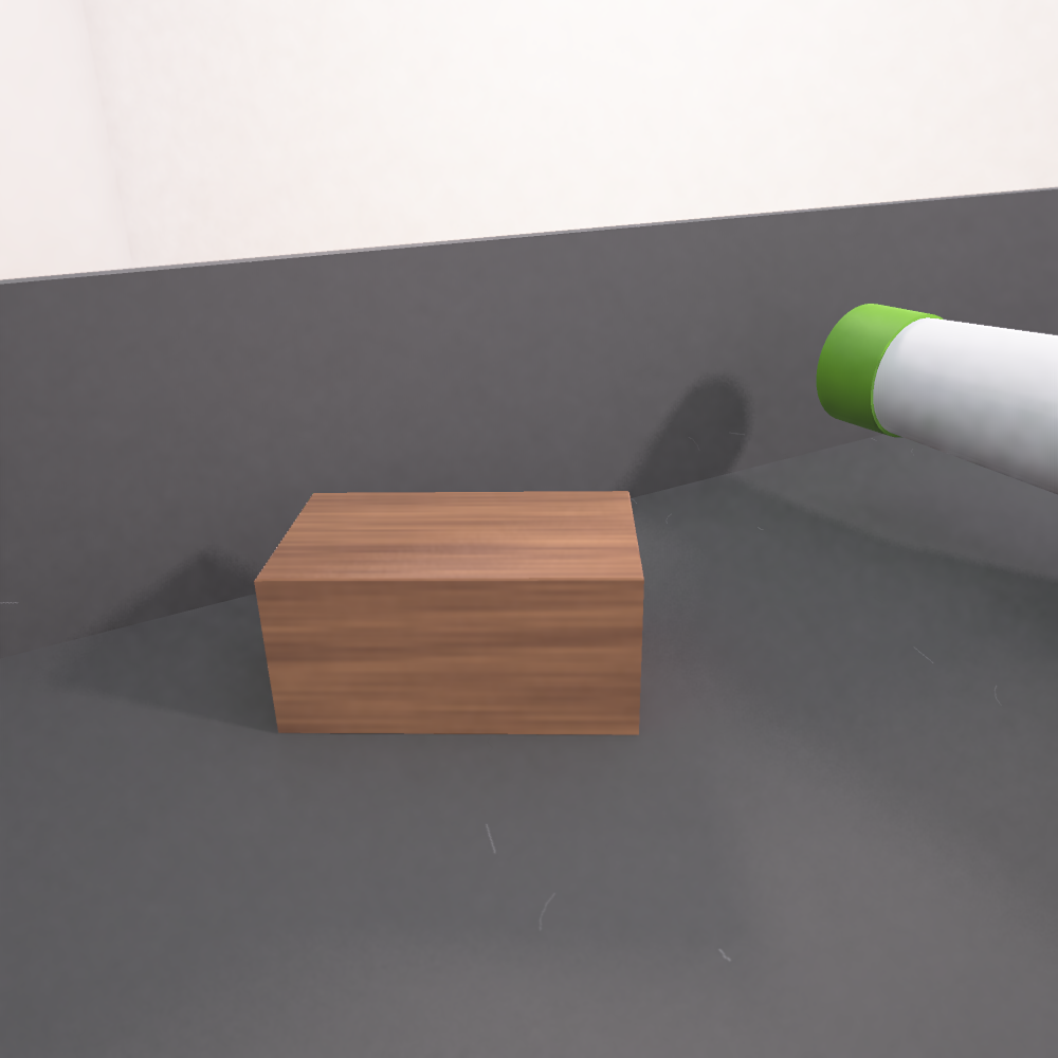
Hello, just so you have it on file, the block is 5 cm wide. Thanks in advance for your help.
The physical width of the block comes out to 5 cm.
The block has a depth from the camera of 12 cm.
